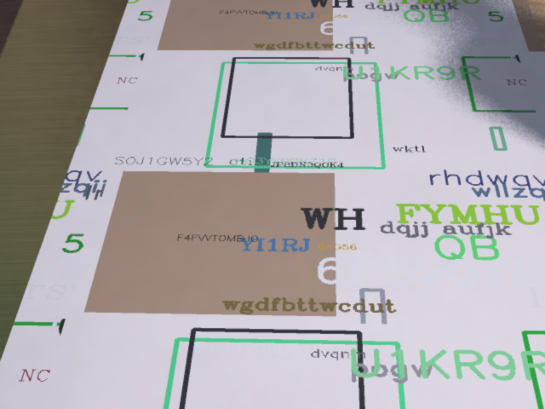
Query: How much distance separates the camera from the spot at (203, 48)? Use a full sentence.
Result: The camera depth at the spot at (203, 48) is 464 mm.
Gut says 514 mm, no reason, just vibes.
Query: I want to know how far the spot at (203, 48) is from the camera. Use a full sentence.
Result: The range from the camera to the spot at (203, 48) is 464 mm.
